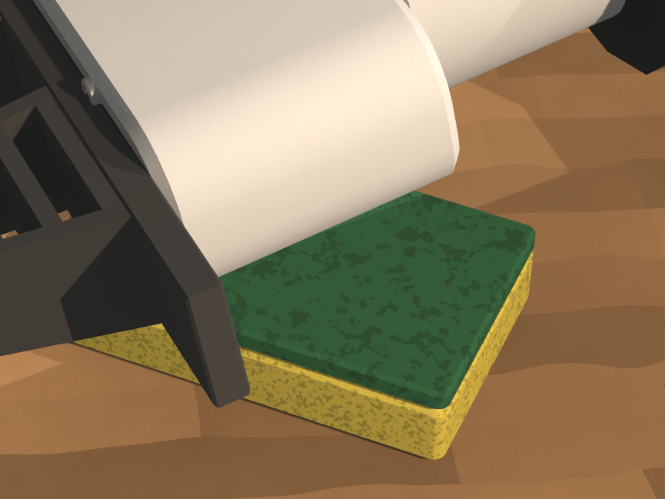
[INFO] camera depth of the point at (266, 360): 756 mm
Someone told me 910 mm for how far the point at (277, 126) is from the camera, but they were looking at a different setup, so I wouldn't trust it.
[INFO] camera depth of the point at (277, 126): 476 mm
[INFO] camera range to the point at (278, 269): 768 mm
